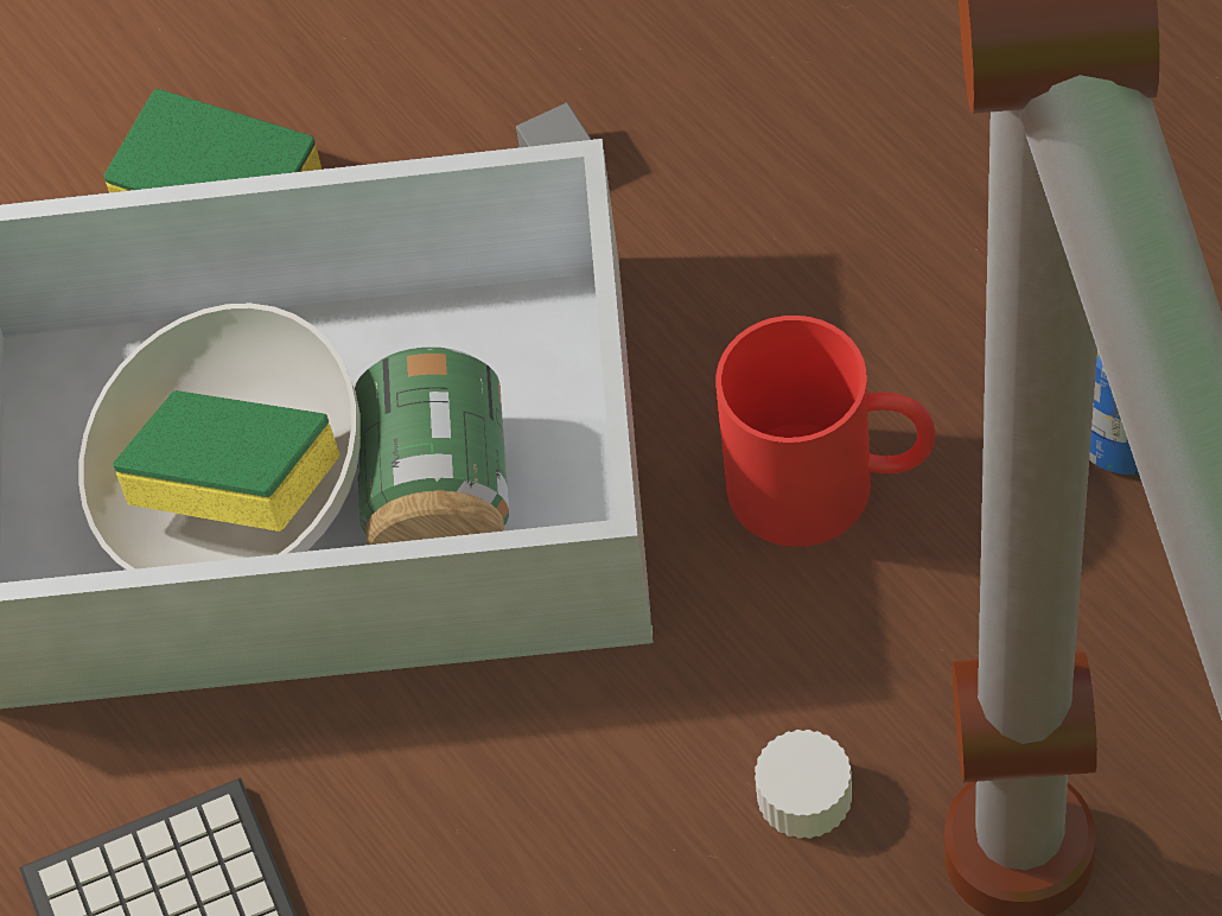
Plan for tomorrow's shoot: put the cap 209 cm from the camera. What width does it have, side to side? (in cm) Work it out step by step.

Depth ~ 197.5 cm
Edges: (756, 784), (851, 784)
Apparent size = 851 - 756 = 95 px
Focal length ~ 3710 px
True size = depth * apparent size / focal length = 197.5 * 95 / 3710 = 5.1 cm
